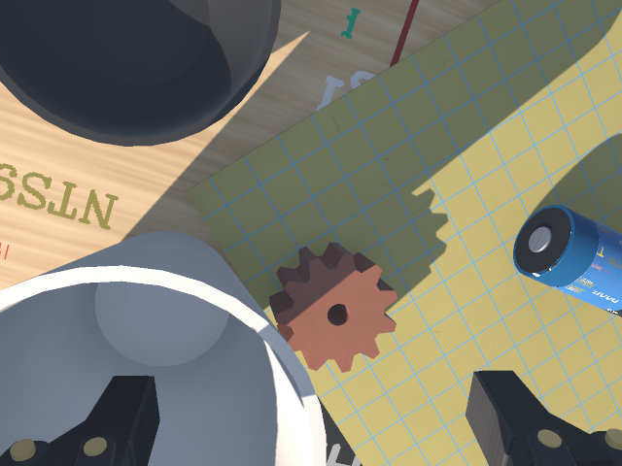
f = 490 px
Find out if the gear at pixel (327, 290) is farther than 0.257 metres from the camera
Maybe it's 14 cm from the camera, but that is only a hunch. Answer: no
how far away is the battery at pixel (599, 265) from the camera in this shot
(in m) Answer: 0.204 metres
